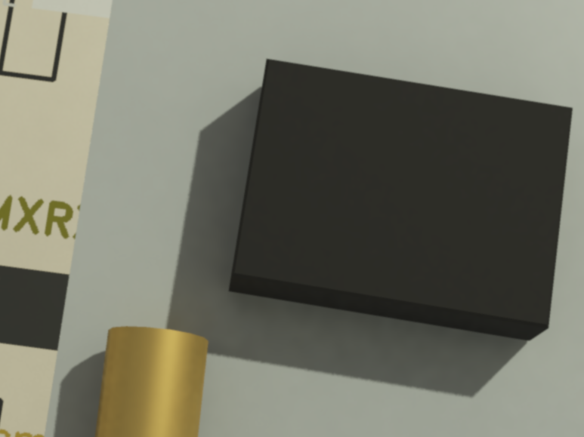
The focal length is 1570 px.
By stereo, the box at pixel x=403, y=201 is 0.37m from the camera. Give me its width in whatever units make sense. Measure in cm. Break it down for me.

Depth ≈ 37.0 cm, as given
Edges: (247, 175), (559, 225)
Apparent size = √((559 - 247)² + (225 - 175)²) = 316 px
True size = depth × apparent size / focal length = 37.0 × 316 / 1570 = 7.4 cm
